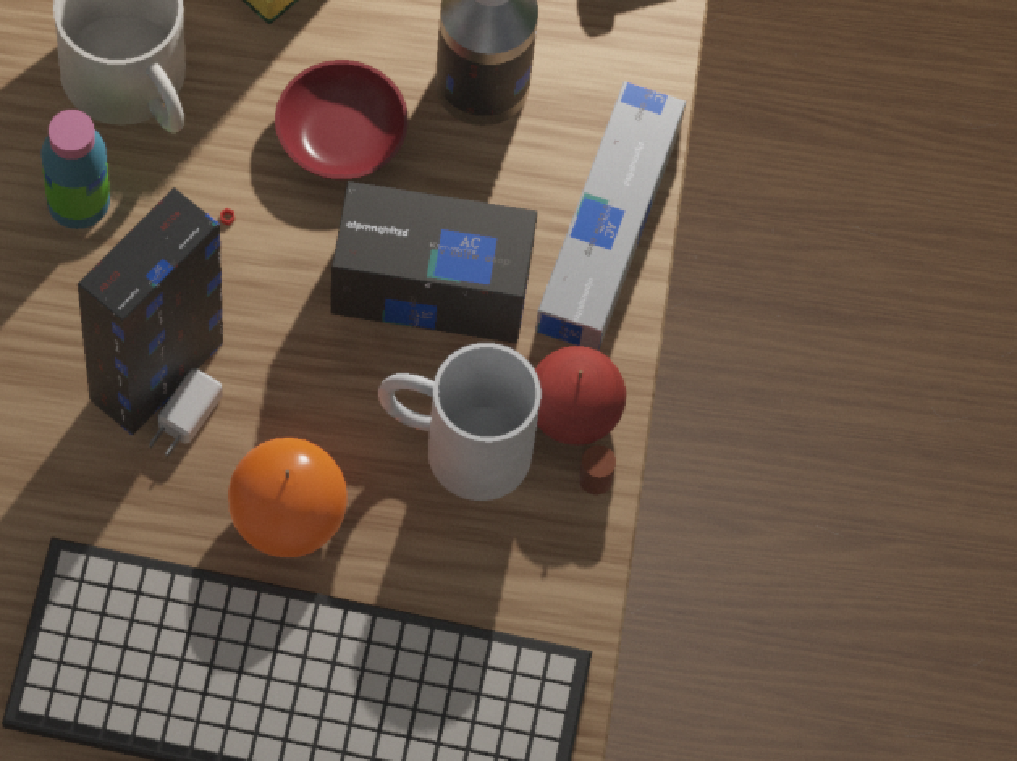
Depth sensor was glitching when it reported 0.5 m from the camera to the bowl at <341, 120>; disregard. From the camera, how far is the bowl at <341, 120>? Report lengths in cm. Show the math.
Physical size ≈ 9.0 cm
Opposite edges: (275, 119), (408, 119)
Size in the image = 408 - 275 = 133 px
Focal length ≈ 4090 px
Distance from the camera = focal length * physical size / size in the image = 4090 * 9.0 / 133 = 276.8 cm
